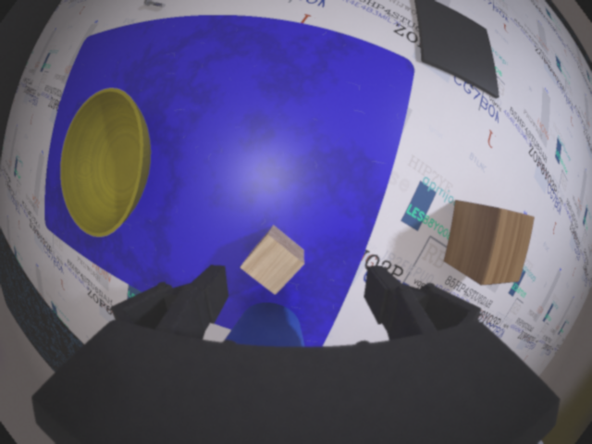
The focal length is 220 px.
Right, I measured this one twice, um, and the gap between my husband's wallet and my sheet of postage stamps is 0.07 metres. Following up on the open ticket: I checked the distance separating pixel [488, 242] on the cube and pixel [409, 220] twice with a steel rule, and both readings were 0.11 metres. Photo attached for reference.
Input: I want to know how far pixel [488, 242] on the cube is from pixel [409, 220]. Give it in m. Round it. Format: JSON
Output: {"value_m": 0.11}
